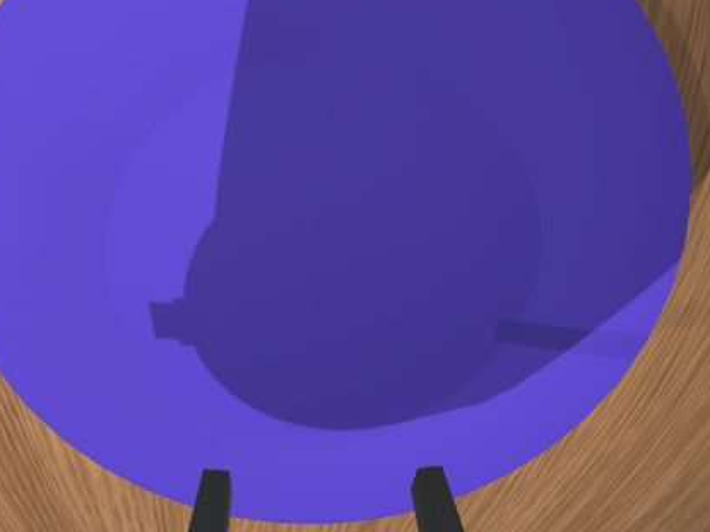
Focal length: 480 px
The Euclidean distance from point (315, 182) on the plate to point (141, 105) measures 2.1 inches.
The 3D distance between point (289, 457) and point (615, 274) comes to 5.9 inches.
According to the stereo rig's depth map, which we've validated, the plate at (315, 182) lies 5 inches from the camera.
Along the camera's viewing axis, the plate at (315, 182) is 5 inches out.
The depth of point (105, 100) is 4.1 inches.
